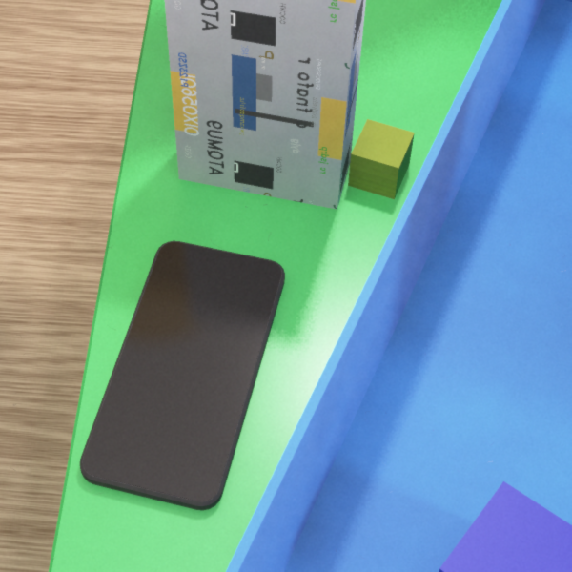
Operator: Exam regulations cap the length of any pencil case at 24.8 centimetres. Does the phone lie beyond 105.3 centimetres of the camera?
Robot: No.
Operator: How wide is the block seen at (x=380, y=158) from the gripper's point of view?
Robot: Looks like 3.4 centimetres.
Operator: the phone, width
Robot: I'd say 7.6 centimetres.
